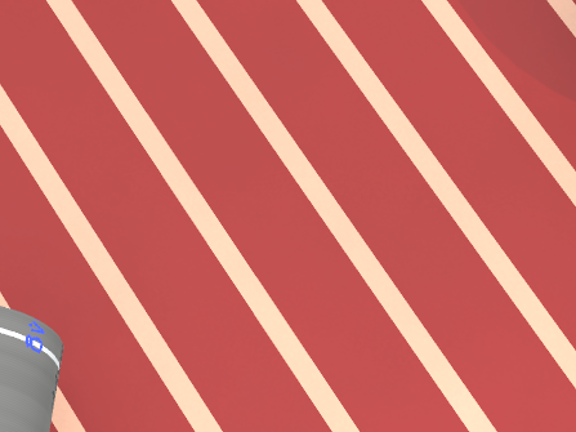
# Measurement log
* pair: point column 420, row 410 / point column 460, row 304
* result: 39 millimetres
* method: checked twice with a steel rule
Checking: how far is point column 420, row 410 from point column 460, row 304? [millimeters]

39 millimetres

